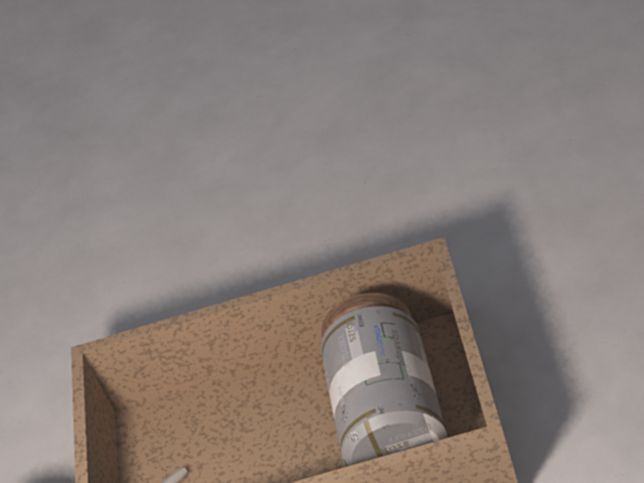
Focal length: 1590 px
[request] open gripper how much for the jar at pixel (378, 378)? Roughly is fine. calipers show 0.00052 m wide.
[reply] I think there's been a mix-up: it looks like 0.07 m, not 0.00052 m.
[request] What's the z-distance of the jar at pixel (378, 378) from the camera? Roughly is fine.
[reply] 1.12 m
